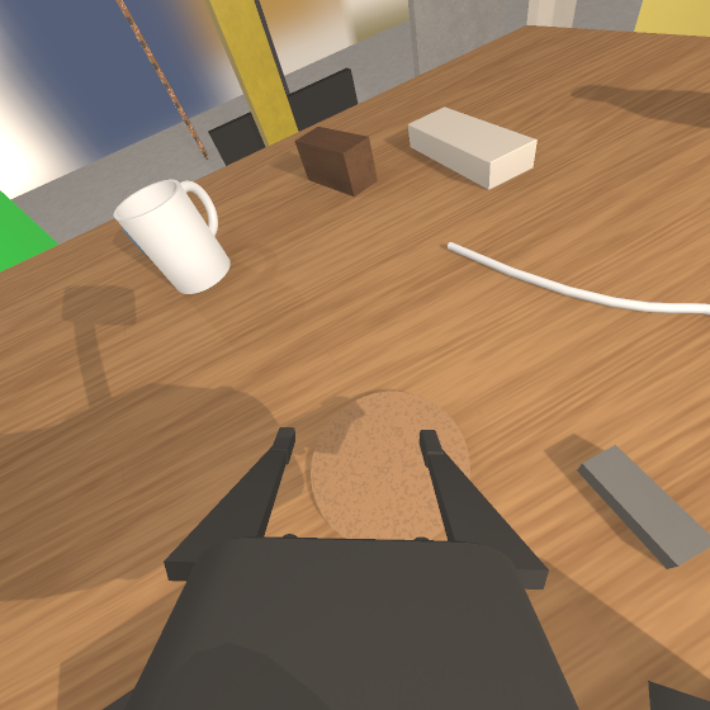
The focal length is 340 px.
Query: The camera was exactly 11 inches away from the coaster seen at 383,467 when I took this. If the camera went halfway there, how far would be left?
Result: That comes to 5.5 inches.
